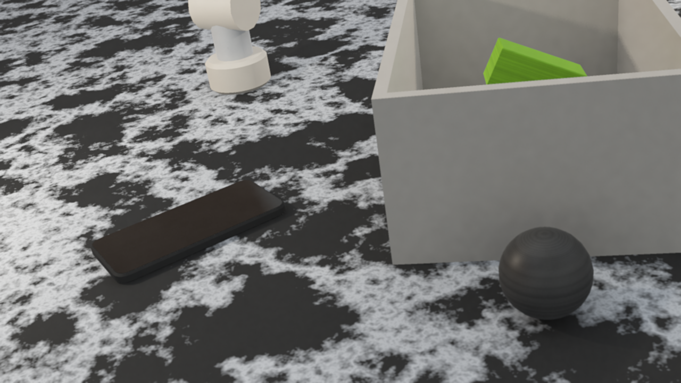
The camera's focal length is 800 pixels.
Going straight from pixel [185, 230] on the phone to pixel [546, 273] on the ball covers 28.5 cm.
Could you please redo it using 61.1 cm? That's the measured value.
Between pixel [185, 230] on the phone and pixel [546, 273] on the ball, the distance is 61.1 cm.
